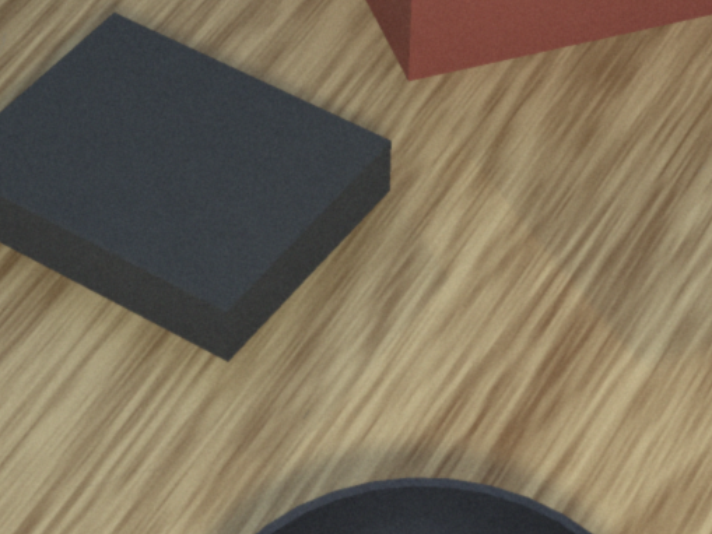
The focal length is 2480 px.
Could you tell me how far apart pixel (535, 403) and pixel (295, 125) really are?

12.2 centimetres

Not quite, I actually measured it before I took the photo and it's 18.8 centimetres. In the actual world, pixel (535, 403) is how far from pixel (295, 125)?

18.8 centimetres

